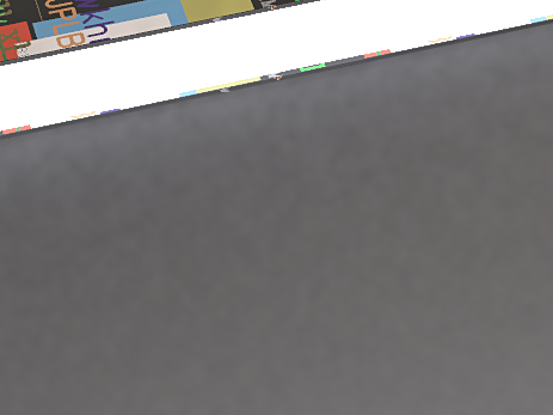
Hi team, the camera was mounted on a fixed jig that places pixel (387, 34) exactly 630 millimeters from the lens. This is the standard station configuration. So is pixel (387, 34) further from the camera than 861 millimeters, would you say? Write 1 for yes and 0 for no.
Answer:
0
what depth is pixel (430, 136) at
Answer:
608 millimeters.
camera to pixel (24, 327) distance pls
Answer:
566 millimeters.
